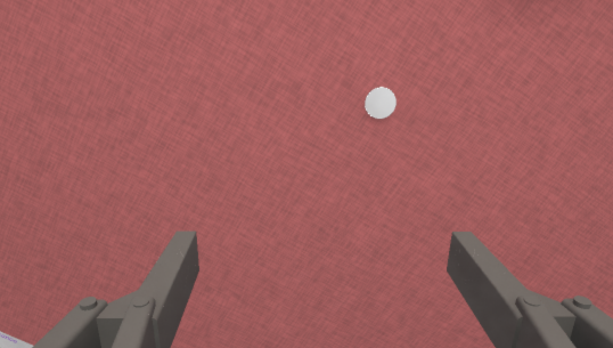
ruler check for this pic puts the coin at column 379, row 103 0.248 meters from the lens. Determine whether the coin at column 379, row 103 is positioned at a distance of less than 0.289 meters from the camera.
yes
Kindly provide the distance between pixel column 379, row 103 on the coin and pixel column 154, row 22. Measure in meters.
0.132 meters
